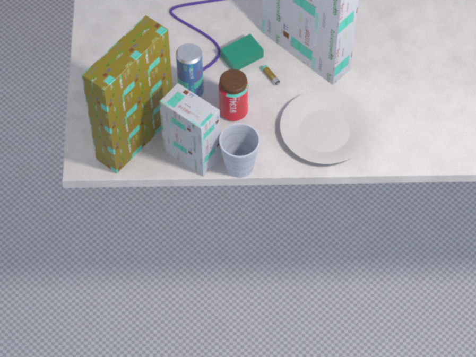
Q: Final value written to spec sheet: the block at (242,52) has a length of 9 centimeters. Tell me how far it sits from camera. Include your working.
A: True size ≈ 9.0 cm (your figure)
Edges: (225, 61), (259, 44)
Size in pixels = √((259 − 225)² + (61 − 44)²) = 38 px
Focal length ≈ 1320 px
Distance = focal length × true size / size in pixels = 1320 × 9.0 / 38 = 312.6 cm
